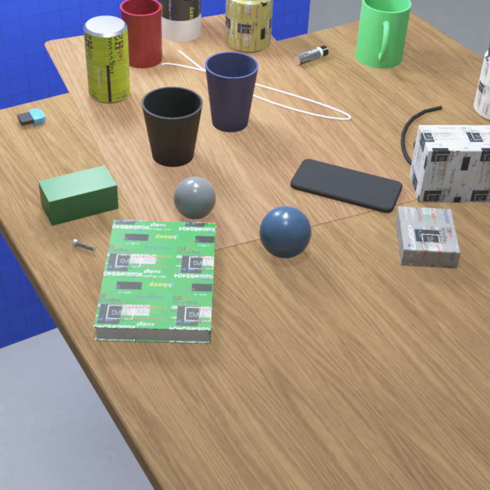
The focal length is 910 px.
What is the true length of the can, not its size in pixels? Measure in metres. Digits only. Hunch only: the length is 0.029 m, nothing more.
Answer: 0.134
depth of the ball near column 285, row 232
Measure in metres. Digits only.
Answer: 1.13
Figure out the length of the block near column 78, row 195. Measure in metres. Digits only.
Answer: 0.103
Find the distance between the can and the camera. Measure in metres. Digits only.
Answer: 1.385
